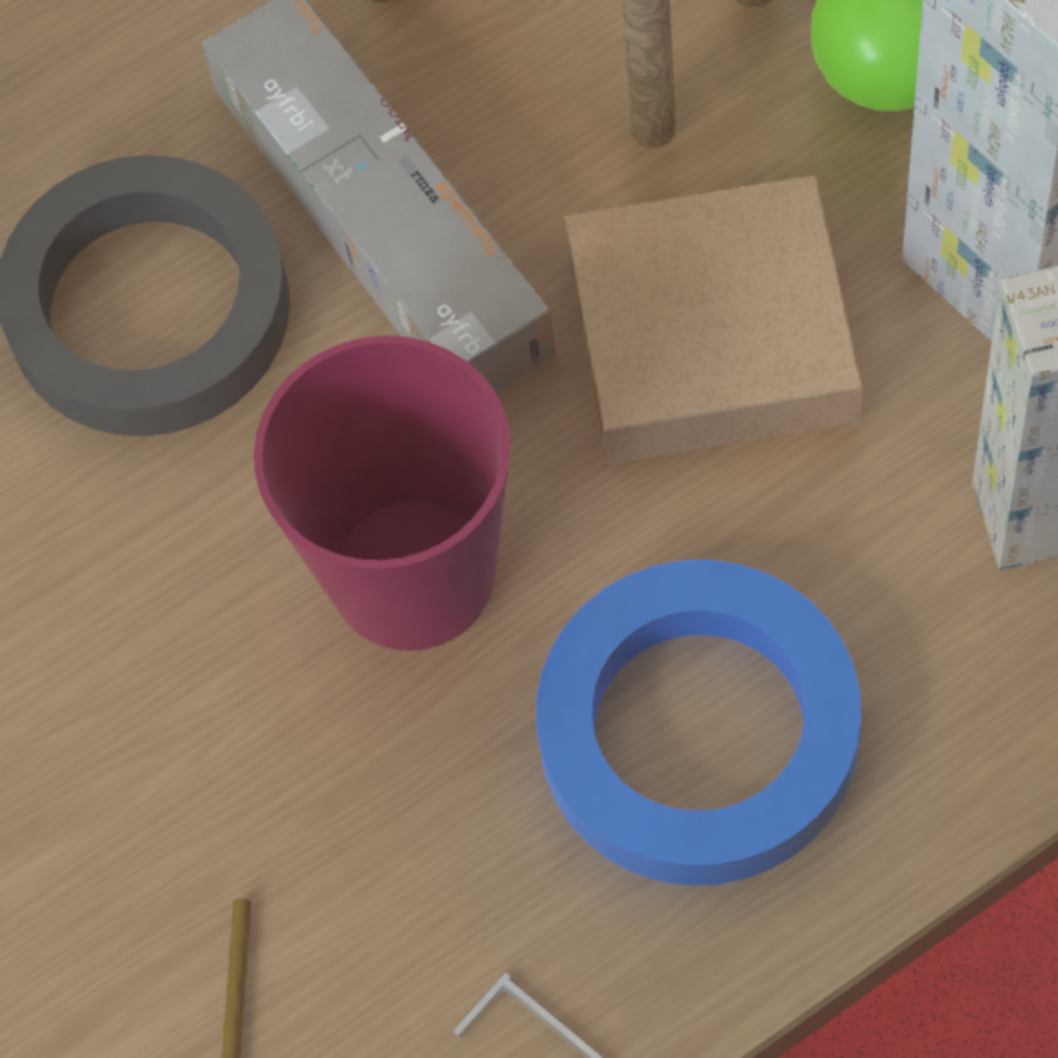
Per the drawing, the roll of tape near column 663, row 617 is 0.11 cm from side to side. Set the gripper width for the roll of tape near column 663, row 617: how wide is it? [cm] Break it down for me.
0.11 cm can't be right, so I'll go by the picture.
Distance ≈ 118.6 cm
Opposite edges: (537, 722), (860, 722)
Apparent span = 860 - 537 = 323 px
Focal length ≈ 3340 px
Physical span = distance · apparent span / focal length = 118.6 · 323 / 3340 = 11.5 cm
